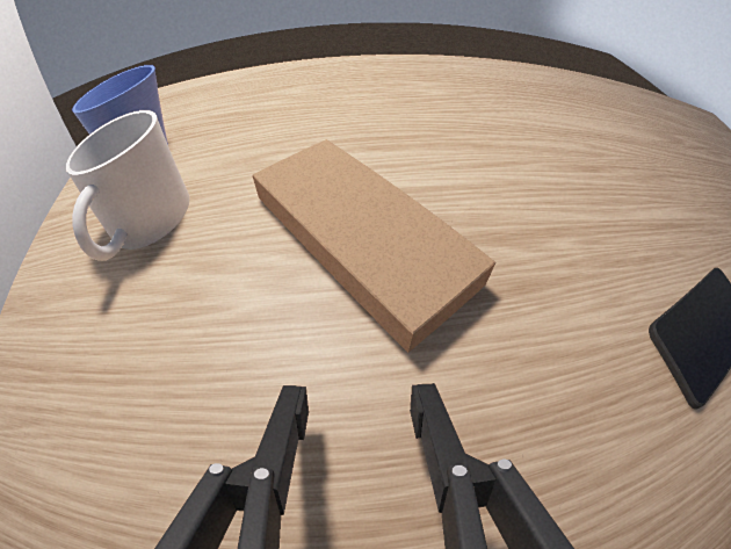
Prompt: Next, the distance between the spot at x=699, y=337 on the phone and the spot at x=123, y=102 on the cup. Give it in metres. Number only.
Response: 0.496

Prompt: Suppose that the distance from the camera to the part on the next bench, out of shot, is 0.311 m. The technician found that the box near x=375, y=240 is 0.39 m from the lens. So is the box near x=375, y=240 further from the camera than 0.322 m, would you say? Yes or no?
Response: yes

